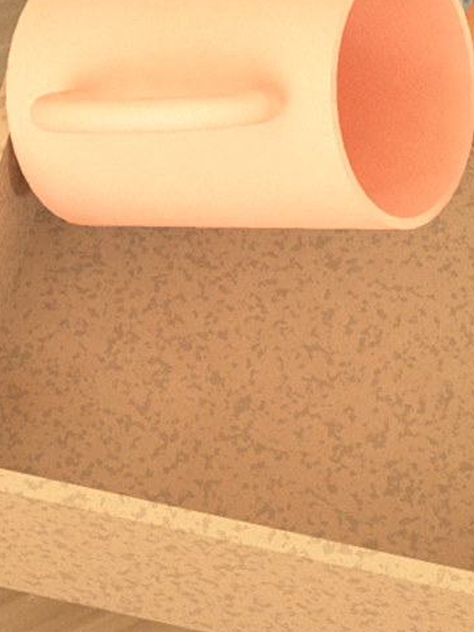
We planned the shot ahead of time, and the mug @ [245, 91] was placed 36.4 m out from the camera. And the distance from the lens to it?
That 36.4 m doesn't fit this picture. I'd estimate 36.4 inches.
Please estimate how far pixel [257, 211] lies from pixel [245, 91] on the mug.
Approximately 2 inches
